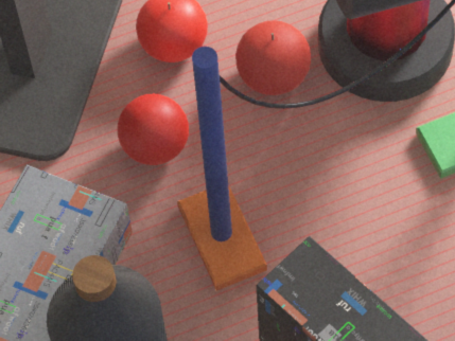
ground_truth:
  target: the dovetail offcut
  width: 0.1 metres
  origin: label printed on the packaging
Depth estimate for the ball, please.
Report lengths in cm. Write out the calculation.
True span ≈ 6.6 cm
Edge pixels: (117, 129), (188, 129)
Span in pixels = 188 − 117 = 71 px
Focal length ≈ 1680 px
Depth = focal length × true span ÷ span in pixels = 1680 × 6.6 ÷ 71 = 156.2 cm
